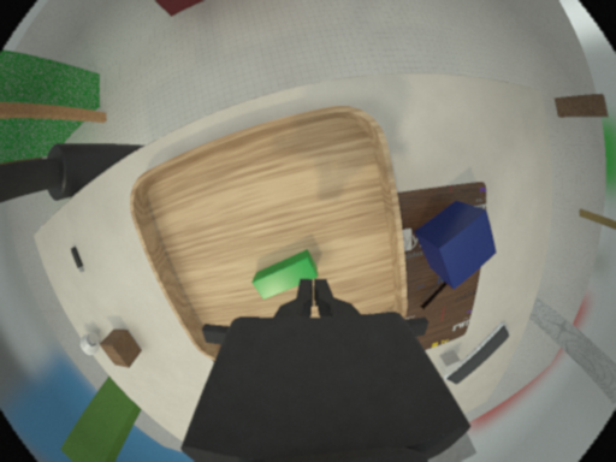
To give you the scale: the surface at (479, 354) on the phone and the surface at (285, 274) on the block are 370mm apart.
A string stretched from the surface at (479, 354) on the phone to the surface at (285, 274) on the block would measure 370mm.
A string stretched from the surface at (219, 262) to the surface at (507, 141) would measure 357mm.
